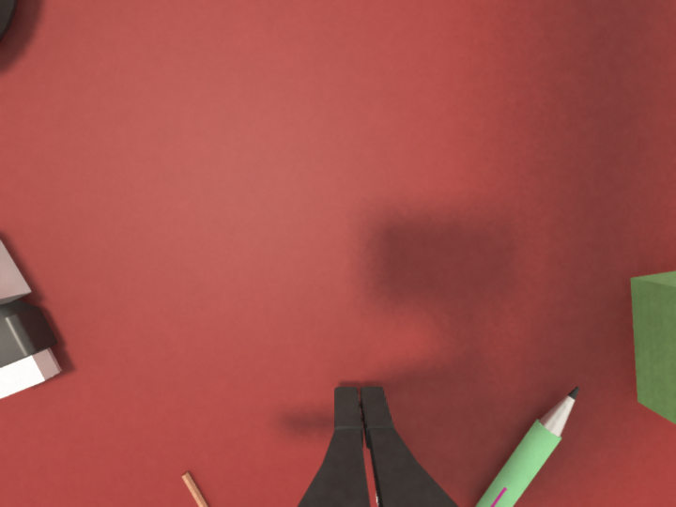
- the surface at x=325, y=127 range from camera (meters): 0.13
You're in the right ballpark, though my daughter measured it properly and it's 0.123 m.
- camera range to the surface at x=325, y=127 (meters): 0.123
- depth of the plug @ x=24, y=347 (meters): 0.118
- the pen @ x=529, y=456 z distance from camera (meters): 0.129
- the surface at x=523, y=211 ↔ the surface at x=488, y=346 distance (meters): 0.058
